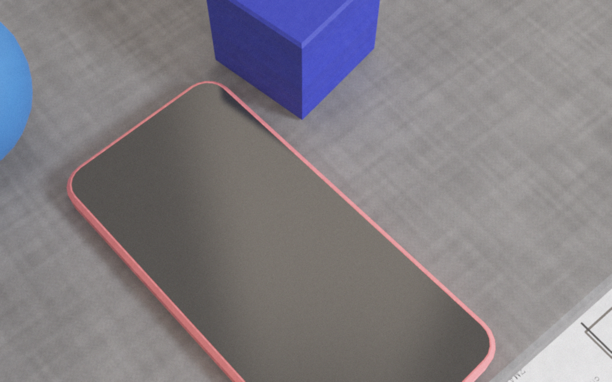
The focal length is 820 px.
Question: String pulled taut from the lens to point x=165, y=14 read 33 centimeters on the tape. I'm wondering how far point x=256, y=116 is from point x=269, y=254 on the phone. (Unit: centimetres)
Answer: 5.5 cm

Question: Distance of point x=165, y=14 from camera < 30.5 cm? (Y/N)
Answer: N

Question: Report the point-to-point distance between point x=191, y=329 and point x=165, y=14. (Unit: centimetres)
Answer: 13.6 cm

